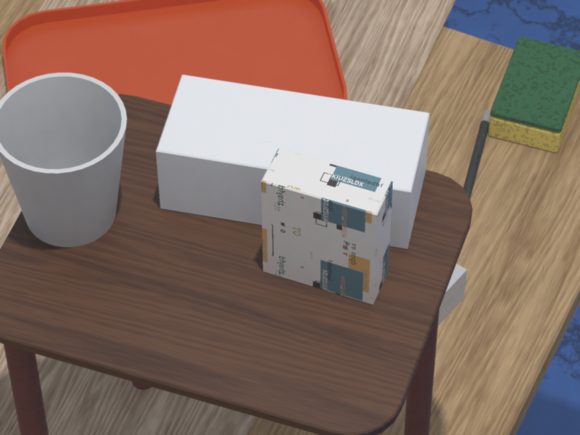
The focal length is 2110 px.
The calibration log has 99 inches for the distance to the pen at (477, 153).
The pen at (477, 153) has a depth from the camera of 99 inches.
